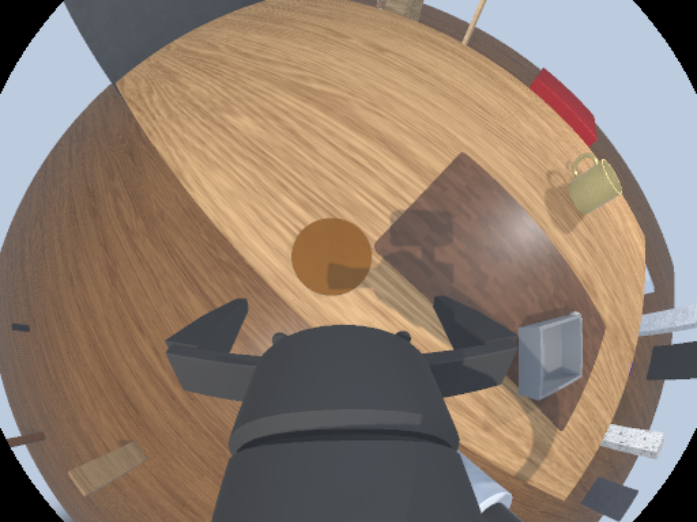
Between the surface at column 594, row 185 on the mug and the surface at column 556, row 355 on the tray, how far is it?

Around 34.7 cm.

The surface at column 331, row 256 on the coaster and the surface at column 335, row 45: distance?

~54.2 cm

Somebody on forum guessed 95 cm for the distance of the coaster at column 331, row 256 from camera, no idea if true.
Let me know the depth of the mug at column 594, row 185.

The mug at column 594, row 185 sits about 28.6 cm away.

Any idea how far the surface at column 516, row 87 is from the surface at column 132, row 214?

About 187.9 cm, straight-line.

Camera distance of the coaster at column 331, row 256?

28 cm from the camera.

